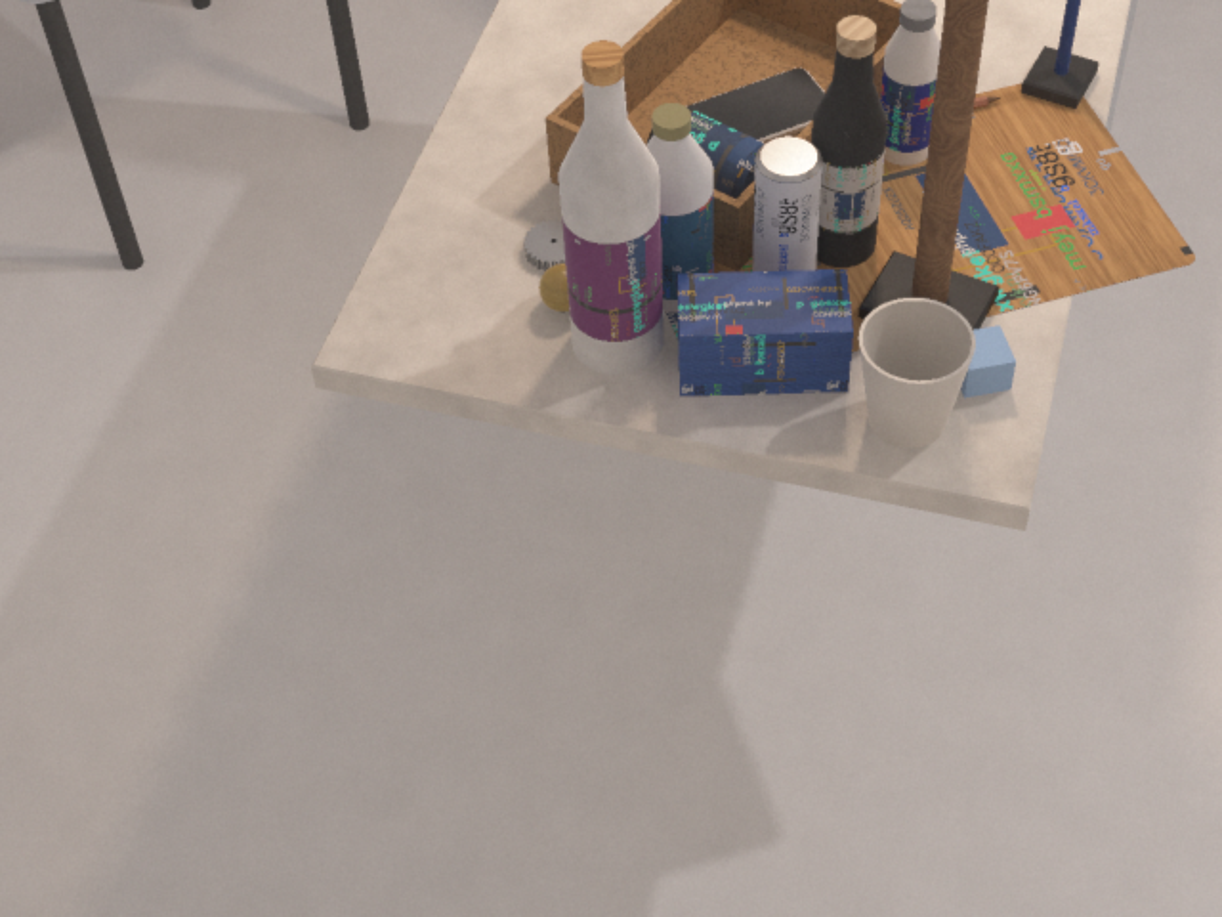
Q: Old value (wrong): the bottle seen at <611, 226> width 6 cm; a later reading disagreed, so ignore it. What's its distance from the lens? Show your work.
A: Physical size ≈ 7.3 cm
Edges: (562, 208), (659, 205)
Size in the image = sqrt((659 - 562)^2 + (208 - 205)^2) = 97 px
Focal length ≈ 1940 px
Distance from the camera = focal length * physical size / size in the image = 1940 * 7.3 / 97 = 146.0 cm
